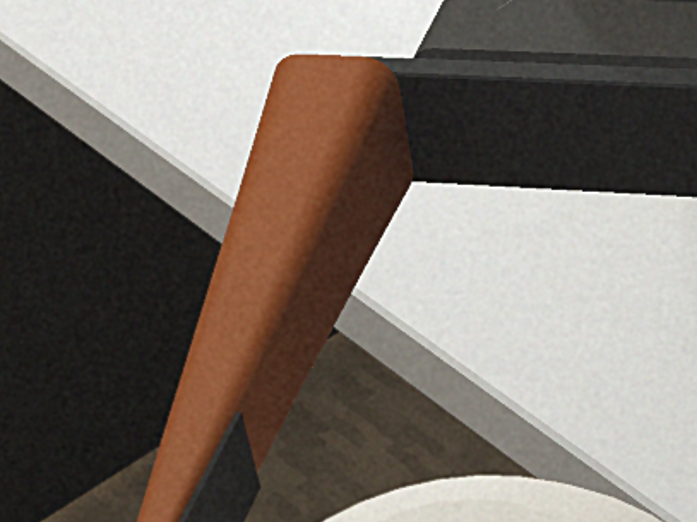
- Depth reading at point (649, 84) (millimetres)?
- Point (649, 84) has a depth from the camera of 313 mm.
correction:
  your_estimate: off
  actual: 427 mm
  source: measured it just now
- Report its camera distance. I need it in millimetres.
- Point (649, 84) is at a depth of 427 mm.
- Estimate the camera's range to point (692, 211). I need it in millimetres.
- The distance between the lens and point (692, 211) is 904 mm.
